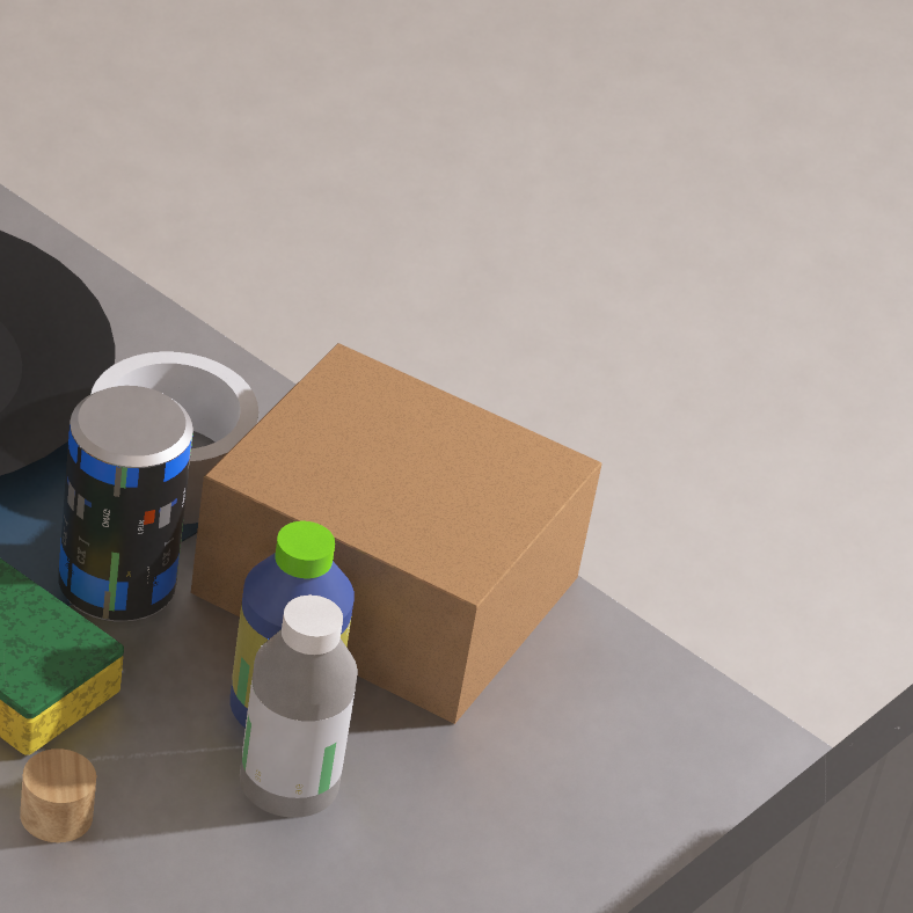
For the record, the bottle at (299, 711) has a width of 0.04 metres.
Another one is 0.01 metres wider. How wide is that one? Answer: That comes to 0.05 metres.
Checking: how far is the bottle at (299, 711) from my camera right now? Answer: It's 1.34 metres away.
